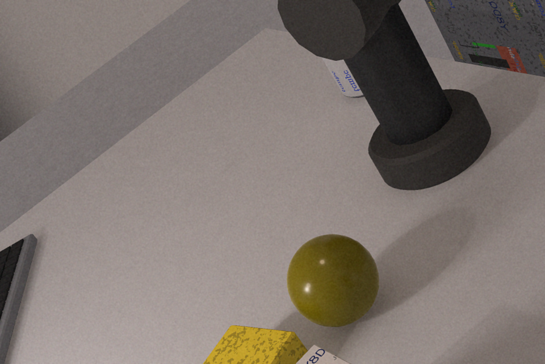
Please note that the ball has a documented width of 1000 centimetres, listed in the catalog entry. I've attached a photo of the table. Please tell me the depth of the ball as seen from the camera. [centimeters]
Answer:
59.6 centimetres
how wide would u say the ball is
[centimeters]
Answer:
1000 centimetres can't be right. It looks like about 6.5 centimetres.
